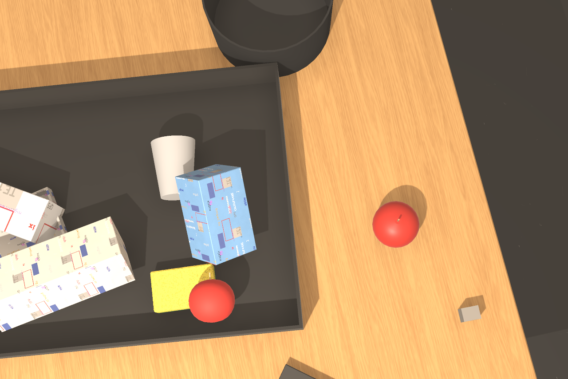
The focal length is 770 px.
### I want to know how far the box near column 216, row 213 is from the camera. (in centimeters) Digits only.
108.9

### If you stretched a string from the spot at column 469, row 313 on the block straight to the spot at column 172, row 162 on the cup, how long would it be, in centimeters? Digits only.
49.4

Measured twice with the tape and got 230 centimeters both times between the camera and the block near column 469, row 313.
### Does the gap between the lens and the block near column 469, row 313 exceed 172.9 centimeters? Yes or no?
yes

